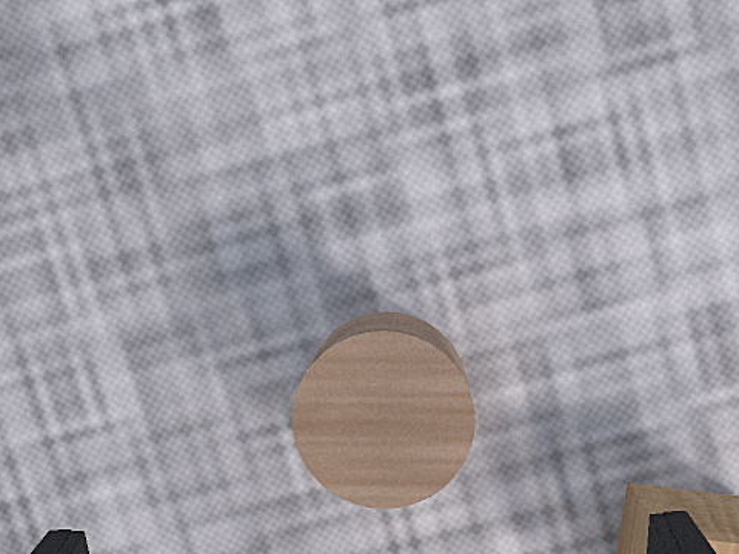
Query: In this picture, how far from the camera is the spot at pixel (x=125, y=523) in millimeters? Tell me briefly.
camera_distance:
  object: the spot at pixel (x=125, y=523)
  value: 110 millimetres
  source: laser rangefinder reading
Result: Depth: 110 millimetres.
